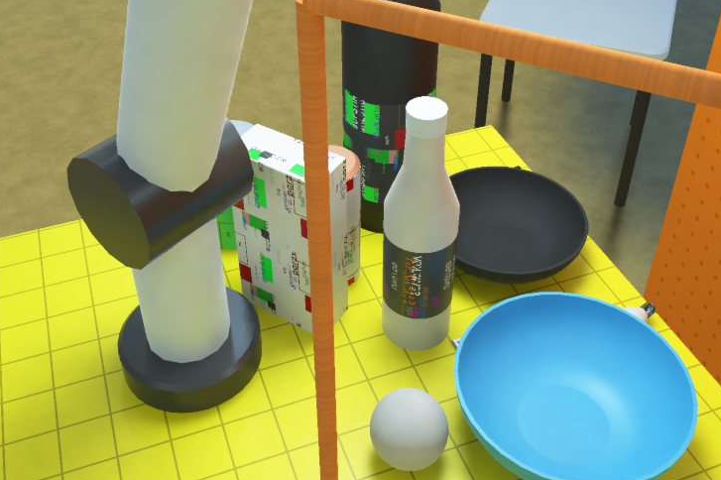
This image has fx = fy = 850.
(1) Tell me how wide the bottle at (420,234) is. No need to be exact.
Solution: ~0.06m.
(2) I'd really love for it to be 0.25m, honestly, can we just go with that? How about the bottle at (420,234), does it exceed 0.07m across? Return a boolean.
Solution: False
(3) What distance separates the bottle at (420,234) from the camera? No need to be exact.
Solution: ~0.65m.
